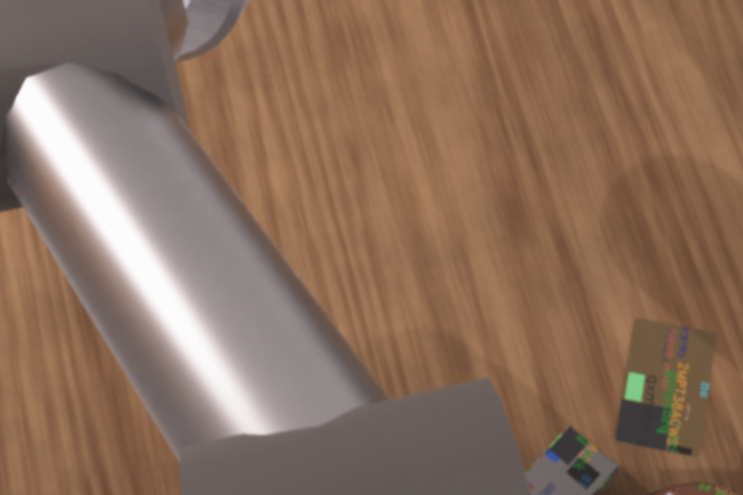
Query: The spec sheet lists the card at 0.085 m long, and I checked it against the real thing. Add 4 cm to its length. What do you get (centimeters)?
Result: 12.5 cm
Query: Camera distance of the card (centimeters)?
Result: 91.3 cm
